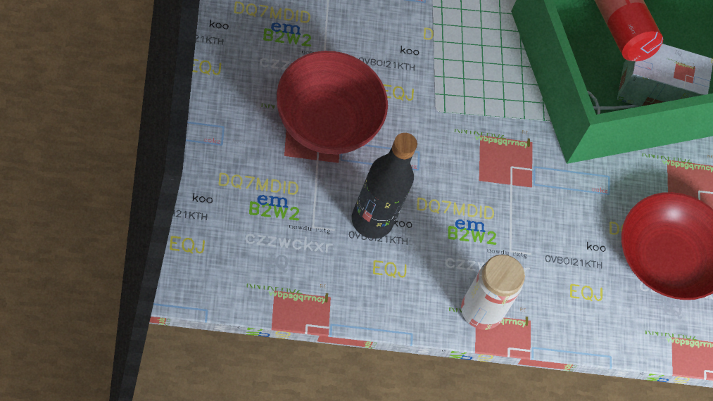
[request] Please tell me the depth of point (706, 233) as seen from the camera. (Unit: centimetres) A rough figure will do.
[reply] 277 cm
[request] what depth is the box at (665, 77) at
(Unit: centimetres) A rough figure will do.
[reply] 279 cm
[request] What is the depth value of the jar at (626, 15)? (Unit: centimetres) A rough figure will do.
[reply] 276 cm
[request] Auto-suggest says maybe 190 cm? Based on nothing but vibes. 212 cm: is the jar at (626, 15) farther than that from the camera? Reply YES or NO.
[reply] YES
